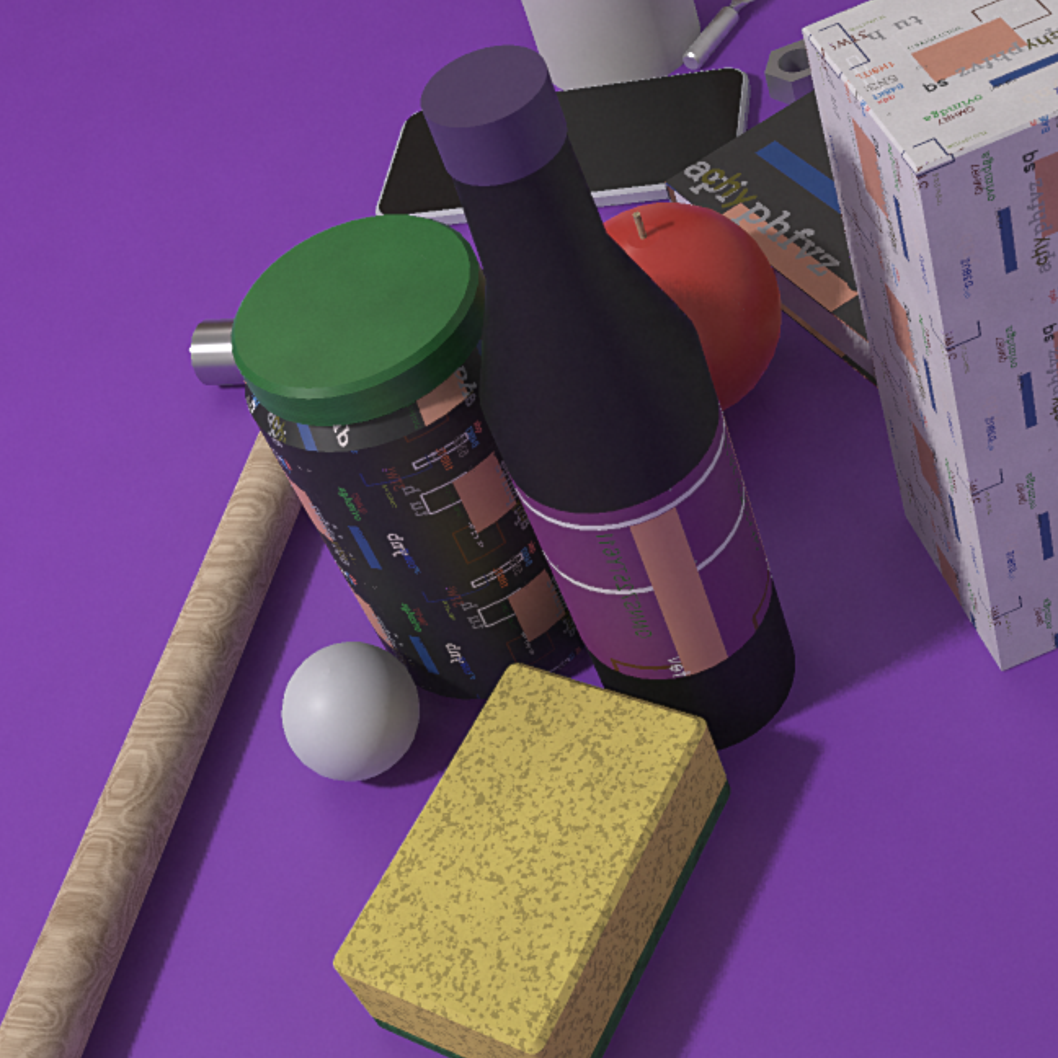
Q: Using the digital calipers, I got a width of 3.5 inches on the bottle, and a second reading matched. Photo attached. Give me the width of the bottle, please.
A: The answer is 3.5 inches.
